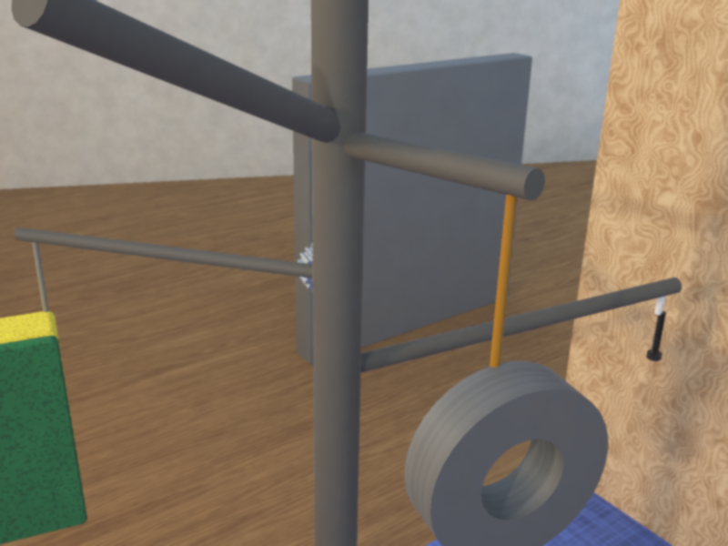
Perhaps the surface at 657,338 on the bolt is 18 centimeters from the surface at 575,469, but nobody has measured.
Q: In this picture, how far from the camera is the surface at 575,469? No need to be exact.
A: 28 centimeters
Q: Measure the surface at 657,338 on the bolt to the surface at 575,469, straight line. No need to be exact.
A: 16 centimeters
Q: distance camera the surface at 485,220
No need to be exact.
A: 231 centimeters
